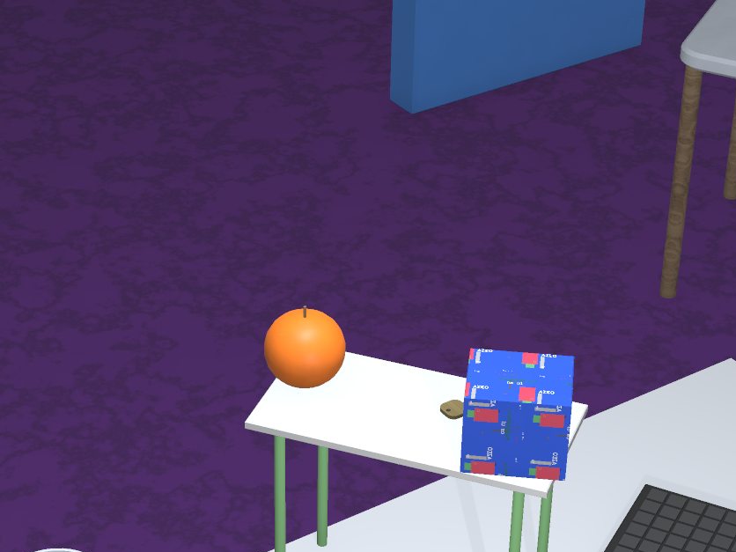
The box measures 0.08 m across.
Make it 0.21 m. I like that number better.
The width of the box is 0.08 m.
